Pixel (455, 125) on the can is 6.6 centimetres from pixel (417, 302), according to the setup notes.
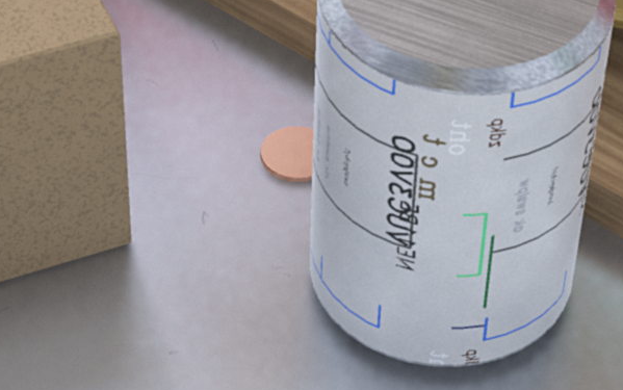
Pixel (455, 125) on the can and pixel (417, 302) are 6.6 centimetres apart.
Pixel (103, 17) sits 58.5 centimetres from the camera.
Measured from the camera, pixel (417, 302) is 58.8 centimetres away.
